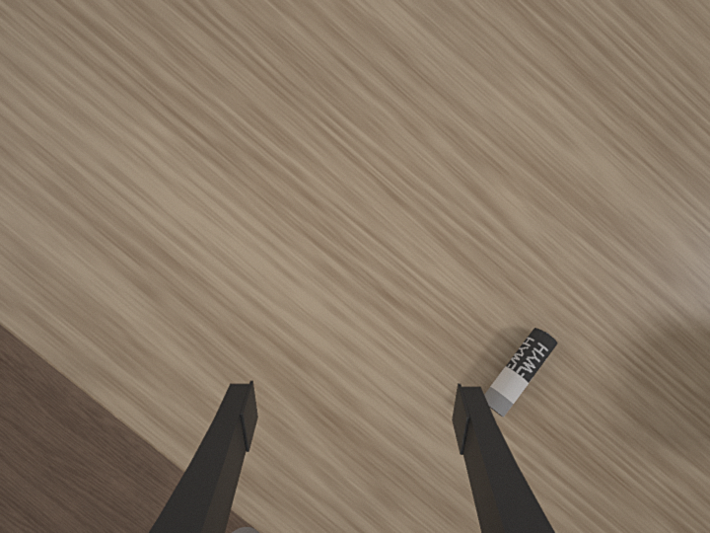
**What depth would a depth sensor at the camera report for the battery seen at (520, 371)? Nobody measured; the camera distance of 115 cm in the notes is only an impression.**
roughly 23 cm

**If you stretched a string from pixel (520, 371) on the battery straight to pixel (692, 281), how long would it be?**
roughly 12 cm

